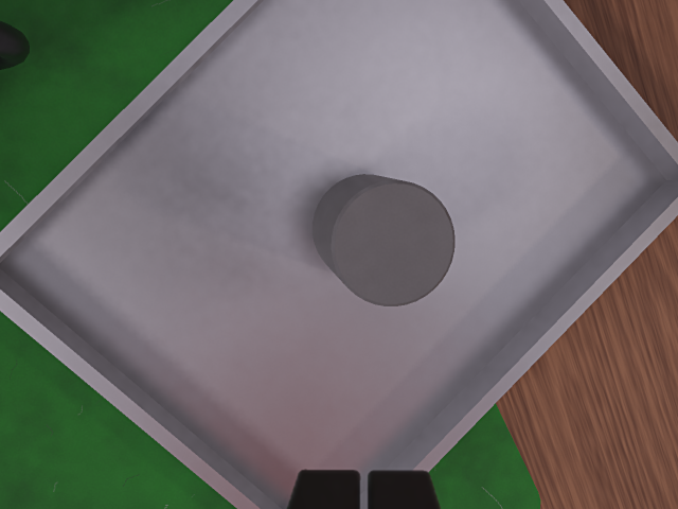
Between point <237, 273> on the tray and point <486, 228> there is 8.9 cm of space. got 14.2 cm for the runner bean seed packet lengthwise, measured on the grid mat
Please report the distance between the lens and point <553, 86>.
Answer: 25.8 cm
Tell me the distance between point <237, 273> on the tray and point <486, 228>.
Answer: 8.9 cm
